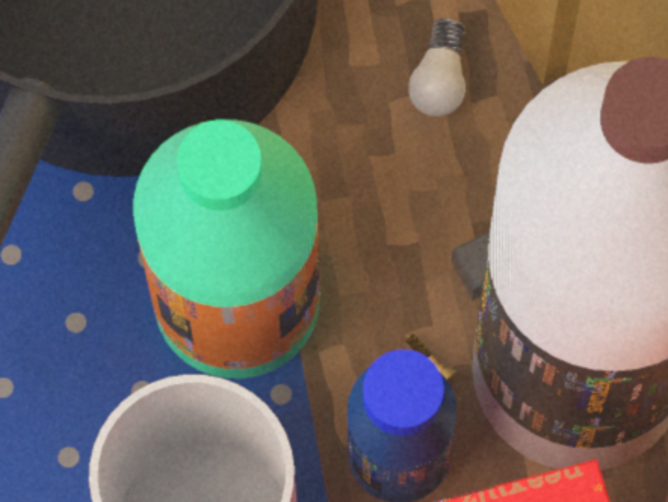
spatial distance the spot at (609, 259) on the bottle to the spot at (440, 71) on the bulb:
27.9 centimeters
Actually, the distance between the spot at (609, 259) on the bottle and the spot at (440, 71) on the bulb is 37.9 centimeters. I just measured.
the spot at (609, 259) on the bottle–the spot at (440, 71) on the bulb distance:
37.9 centimeters
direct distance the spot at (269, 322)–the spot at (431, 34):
22.8 centimeters
